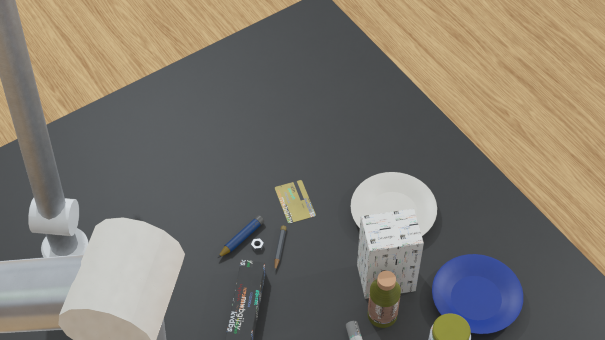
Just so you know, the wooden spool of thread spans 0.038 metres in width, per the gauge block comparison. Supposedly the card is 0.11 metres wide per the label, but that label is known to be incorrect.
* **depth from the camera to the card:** 1.95 metres
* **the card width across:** 0.05 metres
